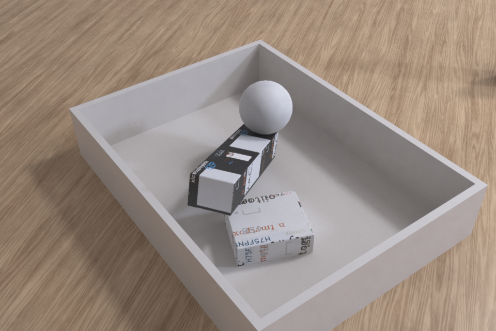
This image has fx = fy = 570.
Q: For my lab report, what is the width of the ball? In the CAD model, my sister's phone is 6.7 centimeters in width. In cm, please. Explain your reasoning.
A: Depth ≈ 69.4 cm
Edge pixels: (238, 107), (292, 107)
Size in the image = 292 − 238 = 54 px
Actual size = depth × size in the image / focal length = 69.4 × 54 / 570 = 6.6 cm
